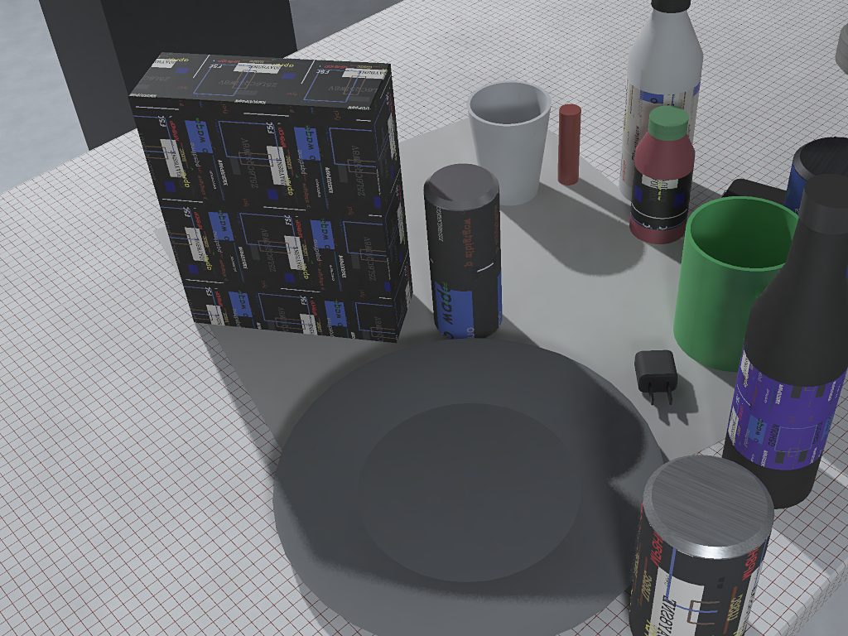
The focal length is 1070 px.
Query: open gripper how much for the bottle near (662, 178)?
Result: The width across the bottle near (662, 178) works out to 4.5 cm.
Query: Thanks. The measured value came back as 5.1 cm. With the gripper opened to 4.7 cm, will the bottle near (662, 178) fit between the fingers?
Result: No
